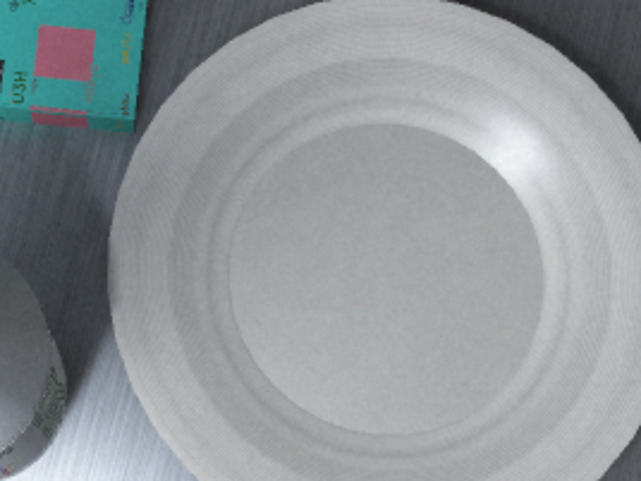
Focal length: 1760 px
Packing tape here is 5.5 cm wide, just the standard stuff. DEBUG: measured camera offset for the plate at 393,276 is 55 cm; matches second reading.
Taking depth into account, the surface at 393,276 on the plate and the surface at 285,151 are 5.1 cm apart.
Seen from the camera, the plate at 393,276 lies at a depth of 55 cm.
